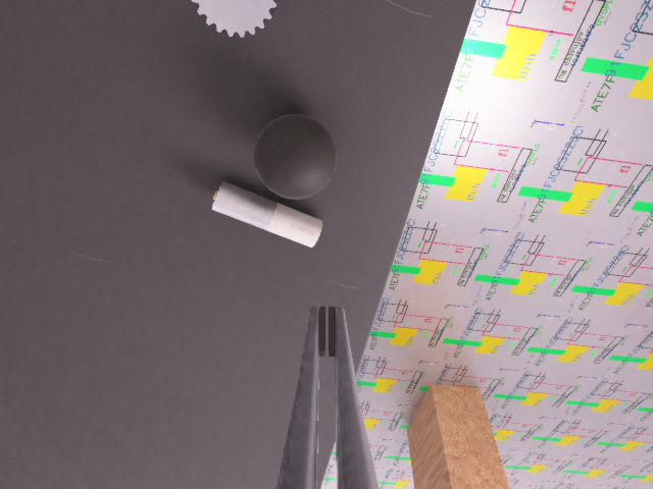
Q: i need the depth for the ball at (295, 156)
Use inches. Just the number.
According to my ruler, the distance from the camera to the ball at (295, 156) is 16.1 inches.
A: 16.1
